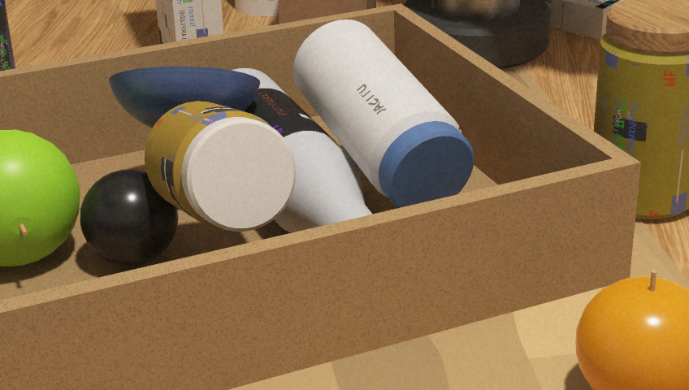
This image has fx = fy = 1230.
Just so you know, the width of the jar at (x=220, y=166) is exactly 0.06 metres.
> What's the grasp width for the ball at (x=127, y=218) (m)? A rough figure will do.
0.05 metres
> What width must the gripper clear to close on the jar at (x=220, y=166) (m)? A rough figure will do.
The stated value is 0.06 metres.
